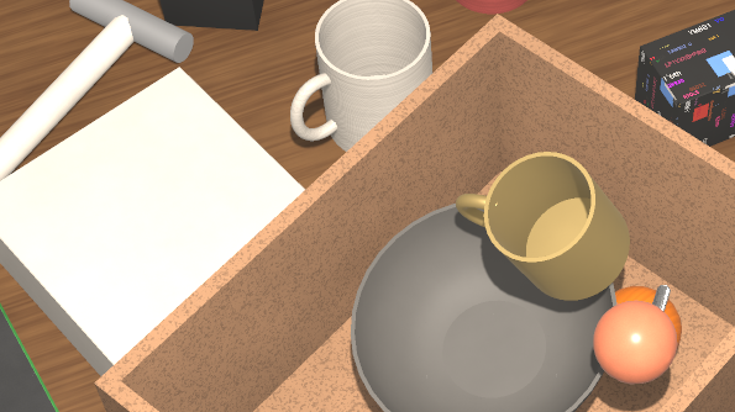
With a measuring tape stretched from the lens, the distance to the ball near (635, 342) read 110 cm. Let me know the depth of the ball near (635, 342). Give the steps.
Distance from the camera = 110.0 cm (your figure)
There's nothing to calculate: the depth is 110.0 cm.
